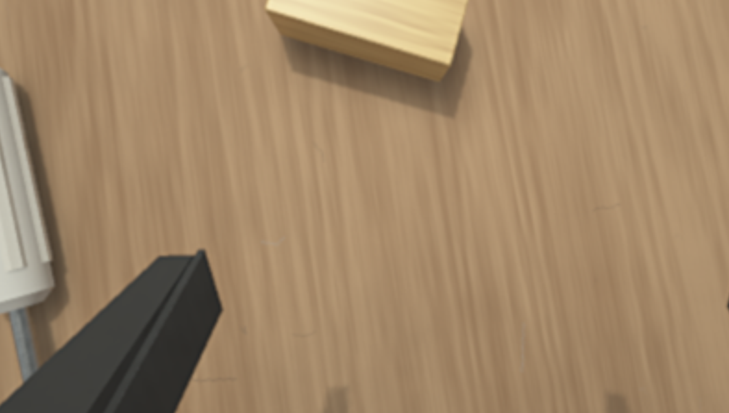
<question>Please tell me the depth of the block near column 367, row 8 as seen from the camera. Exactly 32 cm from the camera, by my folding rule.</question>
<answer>32 cm</answer>
